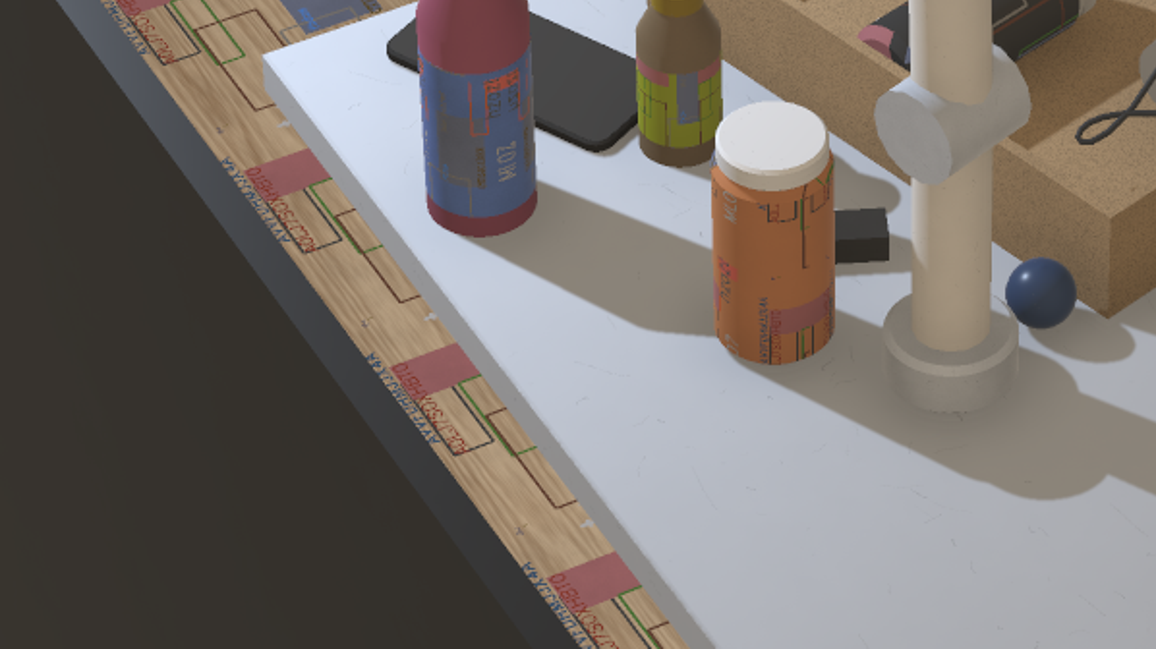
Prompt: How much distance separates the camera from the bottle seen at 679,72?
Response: About 3.71 m

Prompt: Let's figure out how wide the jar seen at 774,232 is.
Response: About 0.07 m

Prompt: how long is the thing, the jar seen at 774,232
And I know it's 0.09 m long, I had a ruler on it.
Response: 0.09 m

